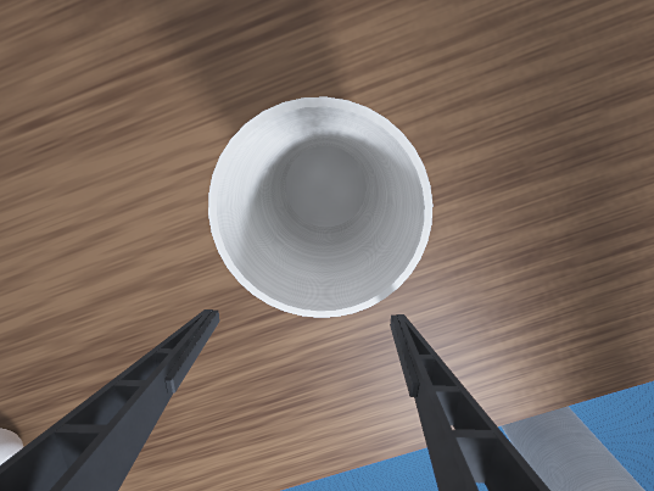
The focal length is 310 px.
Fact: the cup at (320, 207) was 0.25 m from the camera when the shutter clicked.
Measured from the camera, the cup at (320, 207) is 0.25 m away.
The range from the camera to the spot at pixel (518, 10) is 0.211 m.
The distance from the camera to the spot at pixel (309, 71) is 0.225 m.
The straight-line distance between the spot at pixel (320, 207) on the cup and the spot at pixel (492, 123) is 0.146 m.
